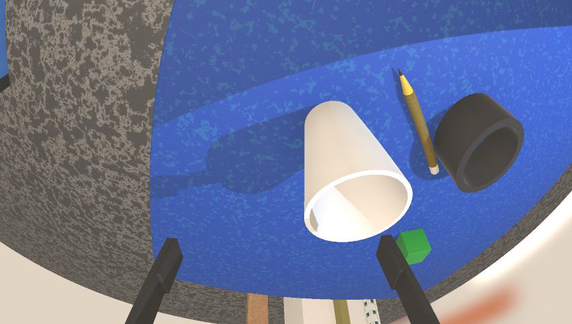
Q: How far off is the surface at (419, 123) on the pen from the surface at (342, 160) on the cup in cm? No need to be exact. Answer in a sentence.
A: The surface at (342, 160) on the cup and the surface at (419, 123) on the pen are 12 centimeters apart.
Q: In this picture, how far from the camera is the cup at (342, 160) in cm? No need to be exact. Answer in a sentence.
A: The camera is separated from the cup at (342, 160) by 13 centimeters.
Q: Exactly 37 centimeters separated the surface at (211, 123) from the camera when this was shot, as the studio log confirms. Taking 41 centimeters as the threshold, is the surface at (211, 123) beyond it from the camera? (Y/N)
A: N
